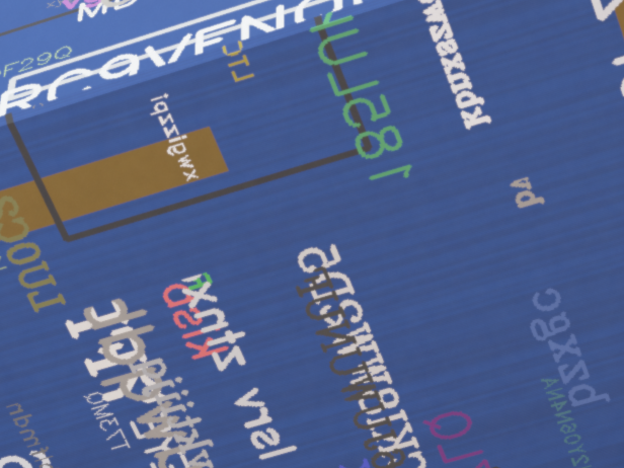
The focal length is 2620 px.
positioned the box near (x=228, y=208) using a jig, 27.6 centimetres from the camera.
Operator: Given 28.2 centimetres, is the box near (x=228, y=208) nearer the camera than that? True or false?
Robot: true
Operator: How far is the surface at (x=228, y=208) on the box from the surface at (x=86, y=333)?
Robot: 2.3 centimetres
